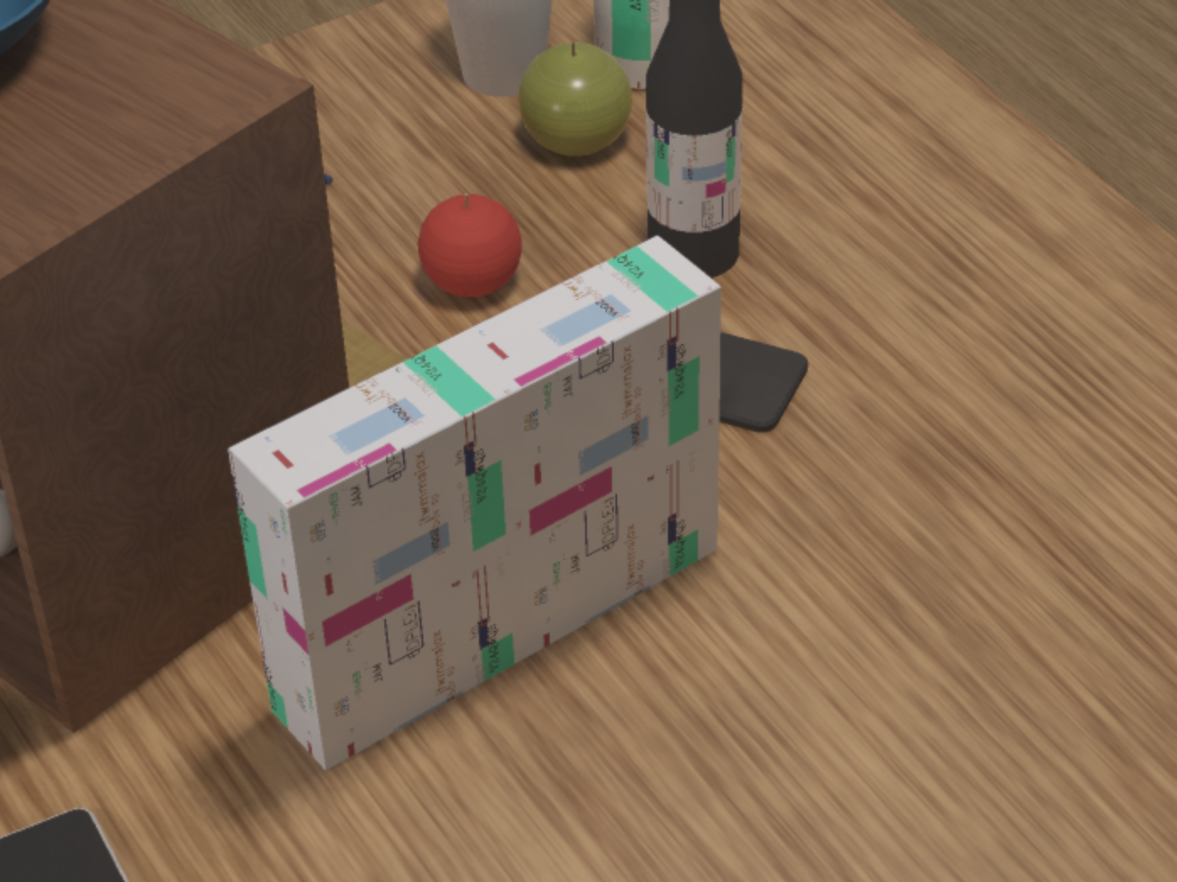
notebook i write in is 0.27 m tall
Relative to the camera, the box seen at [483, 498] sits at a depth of 1.43 m.
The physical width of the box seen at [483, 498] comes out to 0.28 m.
